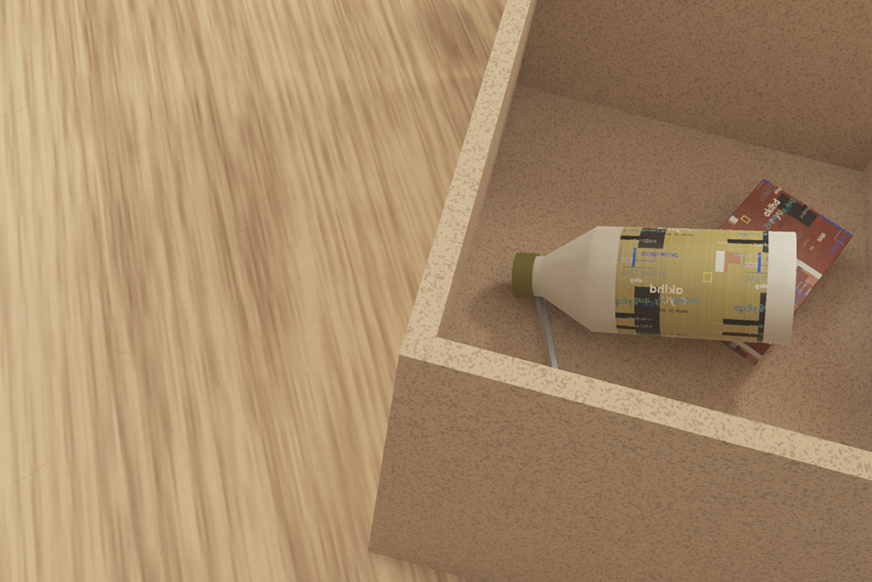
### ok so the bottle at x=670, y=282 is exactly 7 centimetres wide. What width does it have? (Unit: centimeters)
7

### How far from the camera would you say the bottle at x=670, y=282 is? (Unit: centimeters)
59

